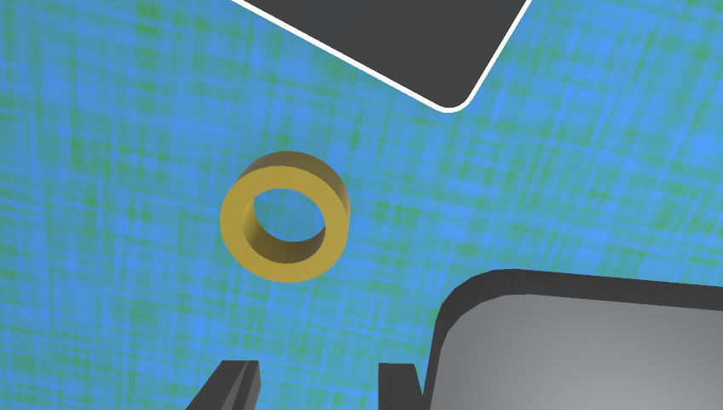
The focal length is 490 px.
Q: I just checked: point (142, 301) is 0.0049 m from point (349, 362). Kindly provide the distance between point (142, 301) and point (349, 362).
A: That 0.0049 m doesn't fit this picture. I'd estimate 0.101 m.
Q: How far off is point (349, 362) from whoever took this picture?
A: roughly 0.238 m
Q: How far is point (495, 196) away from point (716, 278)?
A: roughly 0.106 m
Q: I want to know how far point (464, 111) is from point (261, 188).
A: roughly 0.083 m
